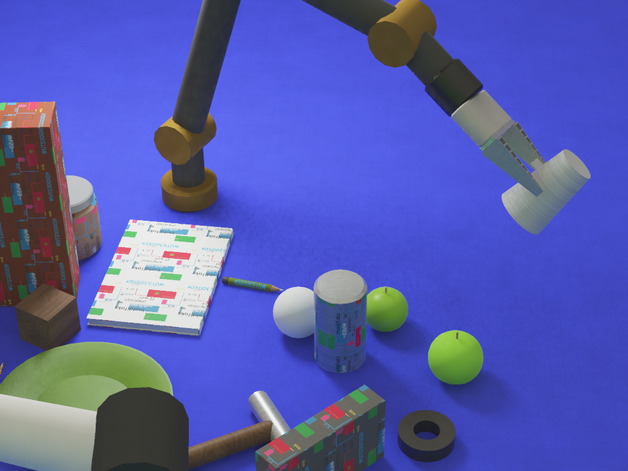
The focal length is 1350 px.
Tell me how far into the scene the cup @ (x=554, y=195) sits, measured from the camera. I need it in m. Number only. 1.7
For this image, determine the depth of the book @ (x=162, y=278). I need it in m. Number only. 1.9
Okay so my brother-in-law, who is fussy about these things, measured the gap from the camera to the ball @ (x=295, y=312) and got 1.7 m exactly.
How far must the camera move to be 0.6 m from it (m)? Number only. 1.1
